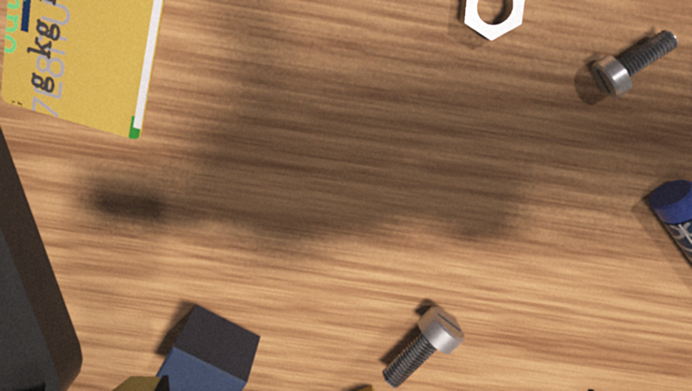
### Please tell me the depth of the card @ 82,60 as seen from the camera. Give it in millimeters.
Depth: 188mm.

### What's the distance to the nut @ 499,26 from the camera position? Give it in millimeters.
Approximately 173mm.

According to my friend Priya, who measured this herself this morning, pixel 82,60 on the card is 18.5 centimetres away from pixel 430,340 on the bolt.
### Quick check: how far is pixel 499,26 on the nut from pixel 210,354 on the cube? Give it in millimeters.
It comes to 175mm.

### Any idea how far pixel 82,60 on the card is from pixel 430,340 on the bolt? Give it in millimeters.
185mm, as you mentioned.

